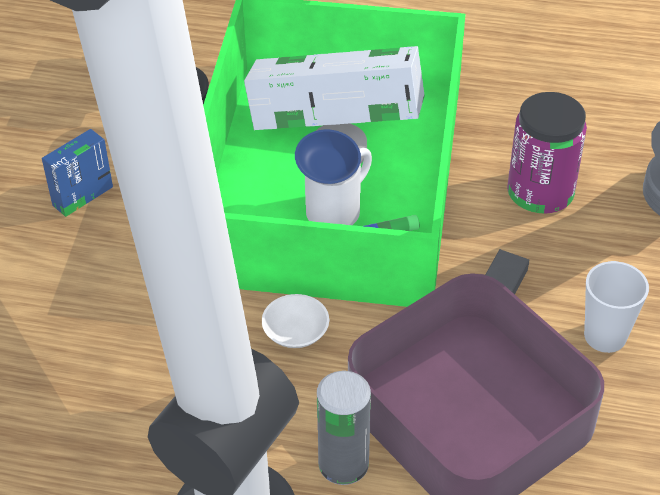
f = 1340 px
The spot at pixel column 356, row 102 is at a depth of 168 cm.
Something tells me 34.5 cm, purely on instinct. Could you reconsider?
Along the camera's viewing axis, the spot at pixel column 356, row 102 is 168 cm out.
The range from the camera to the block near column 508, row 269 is 156.4 cm.
